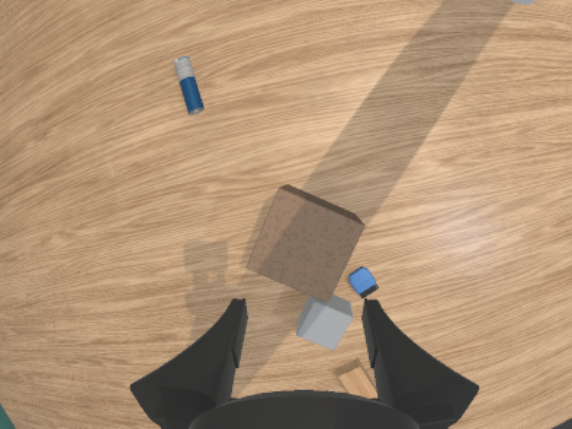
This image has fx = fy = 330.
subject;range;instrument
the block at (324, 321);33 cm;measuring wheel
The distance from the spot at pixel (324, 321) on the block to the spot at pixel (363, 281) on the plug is 6.5 cm.
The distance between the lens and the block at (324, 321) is 33 cm.
